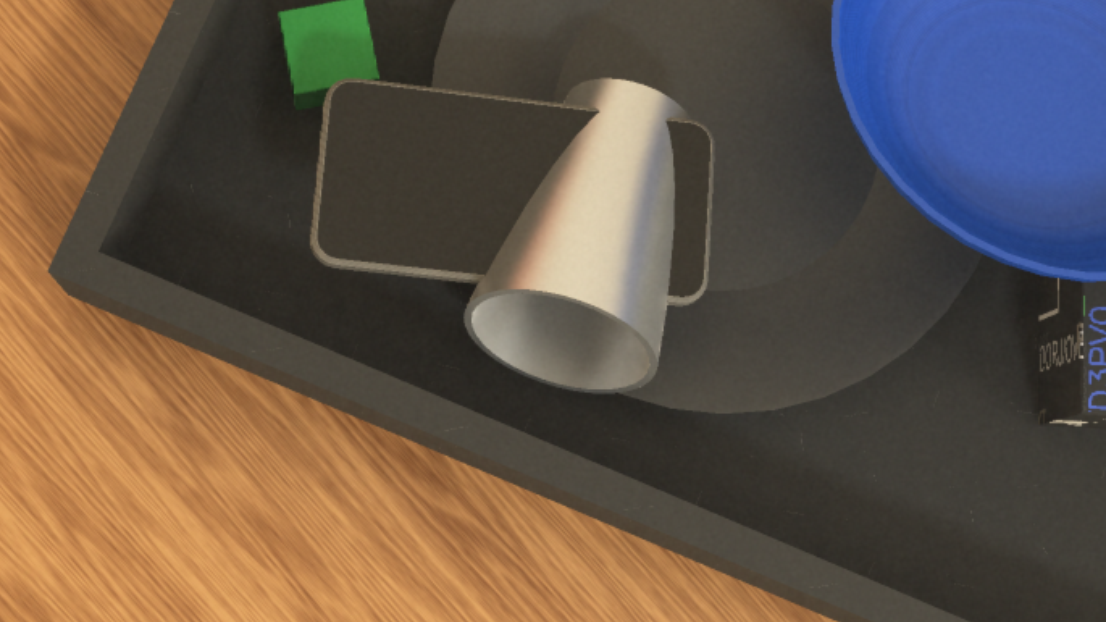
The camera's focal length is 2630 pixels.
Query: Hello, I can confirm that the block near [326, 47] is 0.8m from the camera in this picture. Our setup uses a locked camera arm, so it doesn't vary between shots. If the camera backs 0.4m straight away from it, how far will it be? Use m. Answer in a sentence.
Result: It works out to 1.2m.
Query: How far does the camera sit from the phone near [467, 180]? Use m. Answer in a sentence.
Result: The distance from the camera to the phone near [467, 180] is 0.771m.
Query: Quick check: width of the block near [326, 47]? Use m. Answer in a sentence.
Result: For the block near [326, 47], the width is 0.026m.
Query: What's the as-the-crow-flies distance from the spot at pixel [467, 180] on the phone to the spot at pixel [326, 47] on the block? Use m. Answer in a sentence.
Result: As the crow flies, the spot at pixel [467, 180] on the phone to the spot at pixel [326, 47] on the block is 0.066m.
